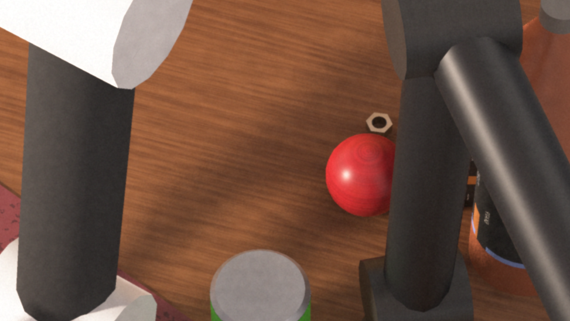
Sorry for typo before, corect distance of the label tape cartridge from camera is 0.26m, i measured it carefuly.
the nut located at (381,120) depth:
1.82m
